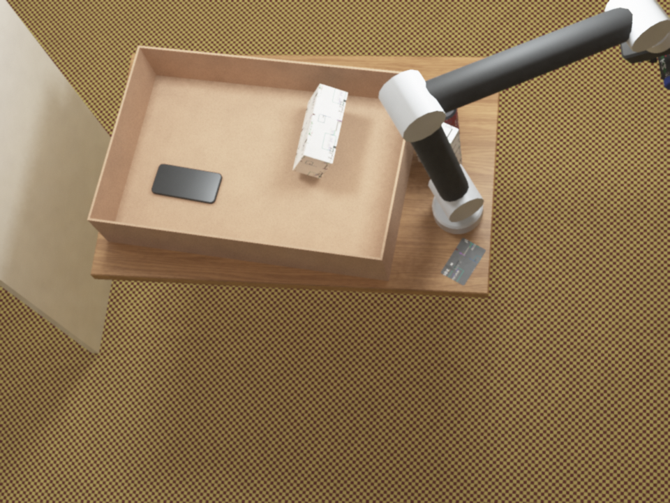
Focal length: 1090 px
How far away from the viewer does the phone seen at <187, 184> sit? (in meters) 2.28 metres
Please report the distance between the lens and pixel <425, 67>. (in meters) 2.3 metres
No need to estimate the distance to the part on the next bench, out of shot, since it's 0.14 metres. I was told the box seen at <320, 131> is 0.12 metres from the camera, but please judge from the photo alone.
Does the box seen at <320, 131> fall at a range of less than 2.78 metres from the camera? yes
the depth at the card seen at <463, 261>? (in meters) 2.14 metres
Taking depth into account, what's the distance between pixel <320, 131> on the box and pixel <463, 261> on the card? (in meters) 0.38 metres
